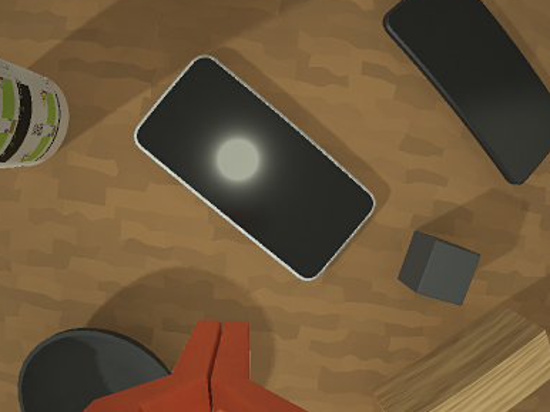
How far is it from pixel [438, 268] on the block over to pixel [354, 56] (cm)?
approx. 14.2 cm
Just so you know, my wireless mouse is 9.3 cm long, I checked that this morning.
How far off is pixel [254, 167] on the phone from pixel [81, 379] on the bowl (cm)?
approx. 18.6 cm
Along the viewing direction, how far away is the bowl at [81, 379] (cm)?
approx. 27 cm
